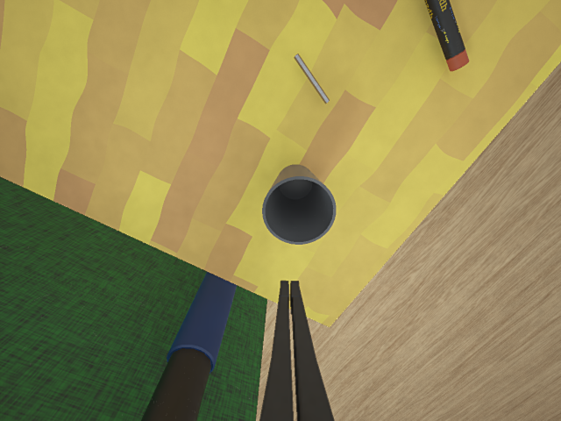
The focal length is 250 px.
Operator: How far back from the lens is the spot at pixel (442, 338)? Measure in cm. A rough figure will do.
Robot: That's 144 centimeters.
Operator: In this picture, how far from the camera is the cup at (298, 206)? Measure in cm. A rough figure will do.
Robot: Looks like 34 centimeters.
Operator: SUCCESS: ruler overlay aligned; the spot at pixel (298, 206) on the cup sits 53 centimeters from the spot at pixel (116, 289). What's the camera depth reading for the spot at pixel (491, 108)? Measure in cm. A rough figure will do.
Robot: The camera is 29 centimeters from the spot at pixel (491, 108).
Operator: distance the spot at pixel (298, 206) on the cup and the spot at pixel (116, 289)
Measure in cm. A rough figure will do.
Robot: I get 53 centimeters.
